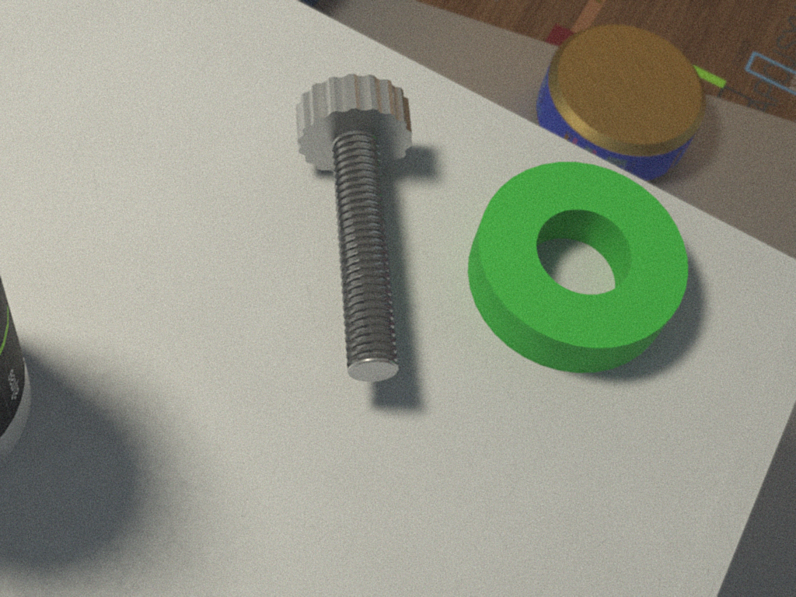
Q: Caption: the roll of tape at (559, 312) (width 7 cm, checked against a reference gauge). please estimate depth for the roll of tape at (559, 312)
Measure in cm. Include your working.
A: Actual size = 7.0 cm (as stated)
Opposite edges: (480, 222), (673, 313)
Size in pixels = sqrt((673 - 480)^2 + (313 - 222)^2) = 213 px
Focal length: about 1250 px
Distance from the camera = focal length * actual size / size in pixels = 1250 * 7.0 / 213 = 41.1 cm
